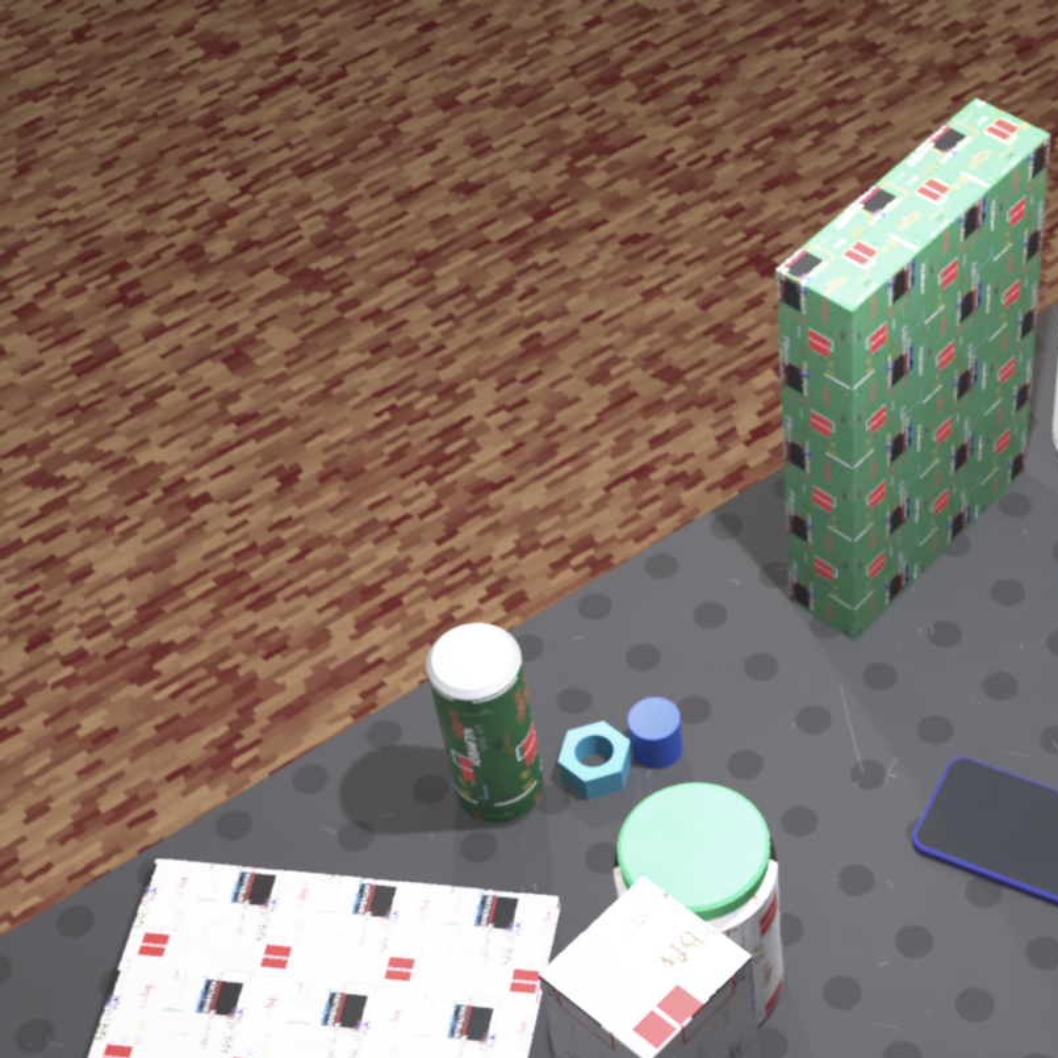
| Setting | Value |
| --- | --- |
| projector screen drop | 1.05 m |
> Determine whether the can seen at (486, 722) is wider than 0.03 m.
yes
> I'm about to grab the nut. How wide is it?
0.04 m
